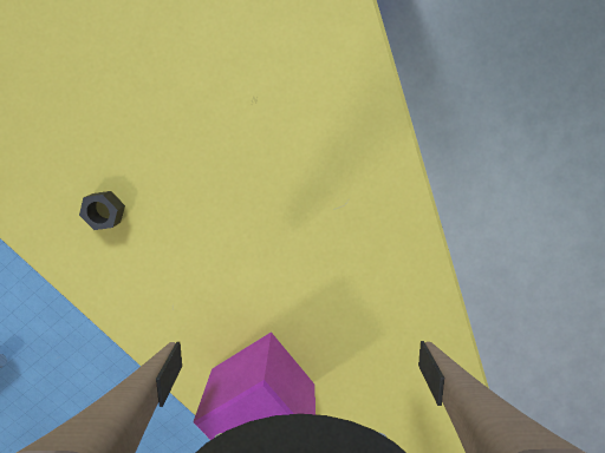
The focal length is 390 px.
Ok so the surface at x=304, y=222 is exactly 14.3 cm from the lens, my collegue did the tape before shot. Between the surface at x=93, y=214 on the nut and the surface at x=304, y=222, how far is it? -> Approximately 7.6 cm.
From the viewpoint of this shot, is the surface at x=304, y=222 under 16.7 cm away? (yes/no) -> Yes.
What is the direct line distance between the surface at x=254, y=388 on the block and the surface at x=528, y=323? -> Approximately 96.9 cm.
